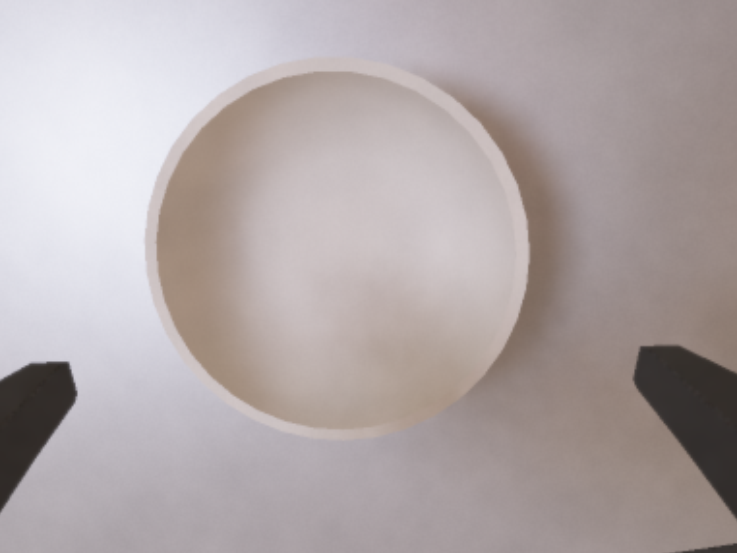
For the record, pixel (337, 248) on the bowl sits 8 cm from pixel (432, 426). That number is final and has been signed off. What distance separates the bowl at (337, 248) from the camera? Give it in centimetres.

Approximately 20 cm

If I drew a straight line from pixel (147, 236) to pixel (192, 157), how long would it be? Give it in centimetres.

Approximately 3 cm

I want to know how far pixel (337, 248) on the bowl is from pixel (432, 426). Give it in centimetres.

8 cm

